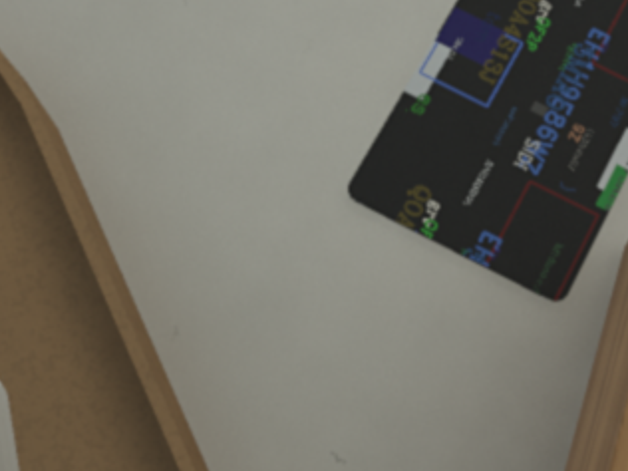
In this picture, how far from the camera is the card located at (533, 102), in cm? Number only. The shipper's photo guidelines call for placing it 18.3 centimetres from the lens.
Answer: 22.9
